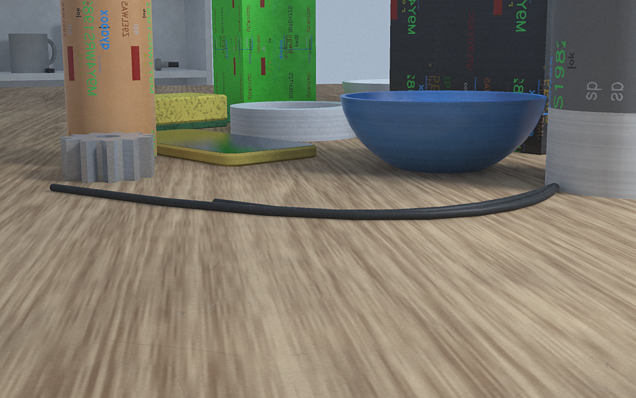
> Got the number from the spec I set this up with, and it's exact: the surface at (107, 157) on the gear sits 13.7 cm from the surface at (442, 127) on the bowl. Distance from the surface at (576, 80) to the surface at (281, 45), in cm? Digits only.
32.3
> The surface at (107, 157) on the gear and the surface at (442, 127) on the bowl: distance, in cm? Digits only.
13.7
